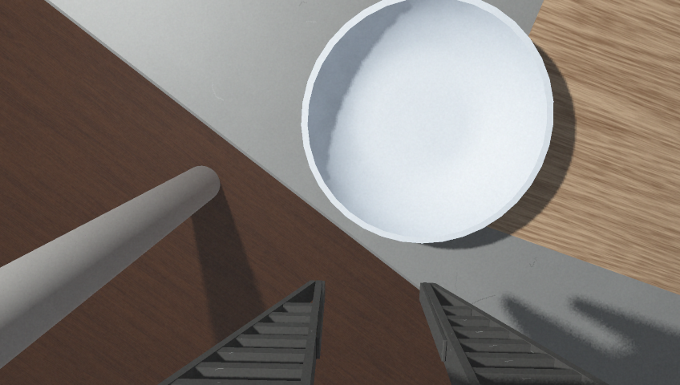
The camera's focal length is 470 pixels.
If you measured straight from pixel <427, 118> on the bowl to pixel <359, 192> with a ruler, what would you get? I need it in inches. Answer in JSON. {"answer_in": 2}
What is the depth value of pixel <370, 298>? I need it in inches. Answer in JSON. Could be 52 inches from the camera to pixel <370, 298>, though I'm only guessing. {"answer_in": 48.6}
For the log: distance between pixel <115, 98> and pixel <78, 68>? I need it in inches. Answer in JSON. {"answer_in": 4.2}
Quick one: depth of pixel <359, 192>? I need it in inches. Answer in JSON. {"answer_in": 9.5}
